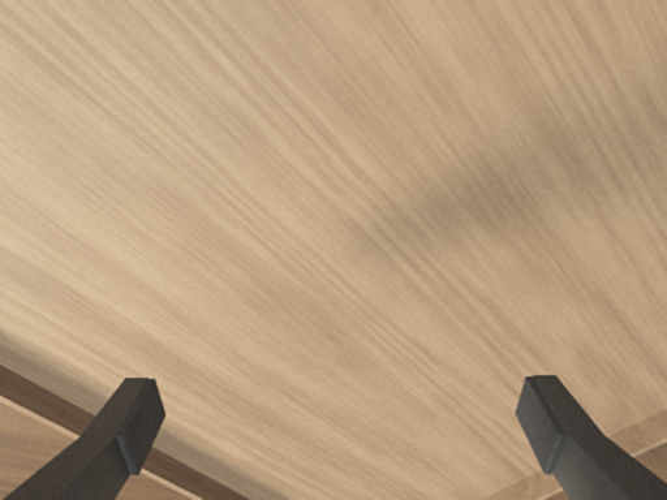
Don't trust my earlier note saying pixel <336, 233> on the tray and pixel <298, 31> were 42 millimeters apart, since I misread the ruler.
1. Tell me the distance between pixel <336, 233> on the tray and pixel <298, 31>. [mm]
58 millimeters.
